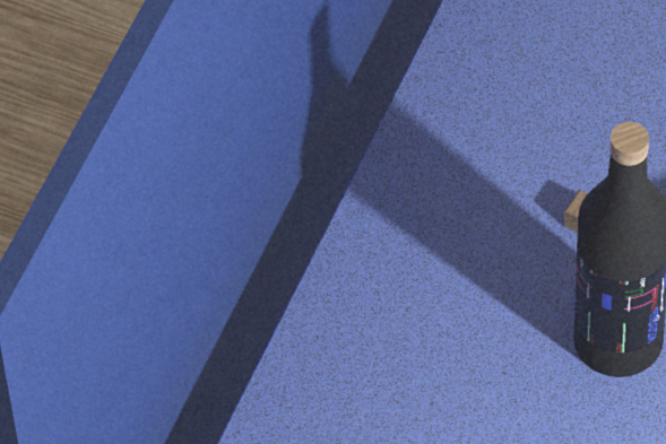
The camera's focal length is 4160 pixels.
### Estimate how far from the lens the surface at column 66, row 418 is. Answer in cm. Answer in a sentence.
The surface at column 66, row 418 sits about 321 cm away.

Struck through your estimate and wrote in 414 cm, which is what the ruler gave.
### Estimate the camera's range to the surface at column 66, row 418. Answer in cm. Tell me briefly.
414 cm, going by the figure you gave.

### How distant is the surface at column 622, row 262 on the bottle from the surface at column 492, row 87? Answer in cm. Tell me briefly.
47 cm

